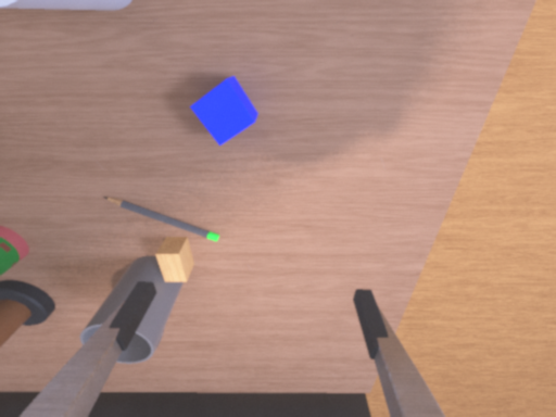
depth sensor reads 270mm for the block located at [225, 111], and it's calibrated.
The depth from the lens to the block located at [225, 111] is 270mm.
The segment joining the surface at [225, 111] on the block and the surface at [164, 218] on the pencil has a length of 216mm.
